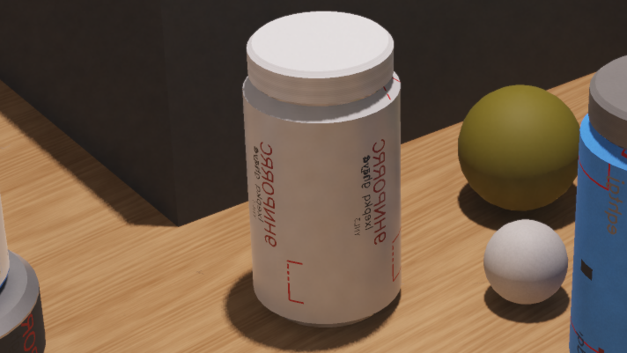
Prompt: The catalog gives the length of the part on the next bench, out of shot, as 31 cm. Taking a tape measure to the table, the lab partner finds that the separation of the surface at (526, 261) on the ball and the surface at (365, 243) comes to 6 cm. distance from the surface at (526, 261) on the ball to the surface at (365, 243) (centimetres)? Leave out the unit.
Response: 6

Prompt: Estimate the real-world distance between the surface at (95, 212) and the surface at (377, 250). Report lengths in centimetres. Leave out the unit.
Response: 14.6

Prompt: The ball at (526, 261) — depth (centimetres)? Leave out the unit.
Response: 62.9

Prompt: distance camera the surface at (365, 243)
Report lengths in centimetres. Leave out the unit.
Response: 62

